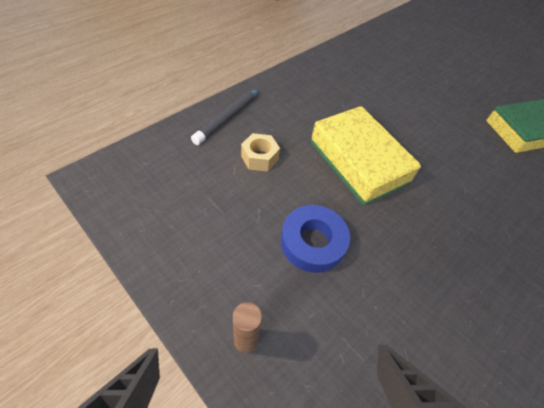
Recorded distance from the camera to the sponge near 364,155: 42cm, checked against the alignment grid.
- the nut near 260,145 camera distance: 45.4cm.
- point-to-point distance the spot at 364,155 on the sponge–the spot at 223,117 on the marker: 19.7cm.
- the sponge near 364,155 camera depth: 42cm.
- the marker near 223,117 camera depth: 47.3cm.
